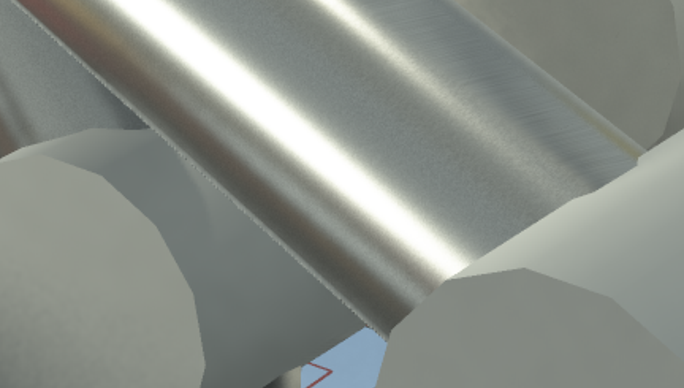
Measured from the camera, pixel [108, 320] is 1077 millimeters away.
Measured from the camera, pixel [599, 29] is 1130 millimeters away.
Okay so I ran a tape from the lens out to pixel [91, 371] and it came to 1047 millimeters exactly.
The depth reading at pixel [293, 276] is 1049 millimeters.
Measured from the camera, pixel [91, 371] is 1047 millimeters away.
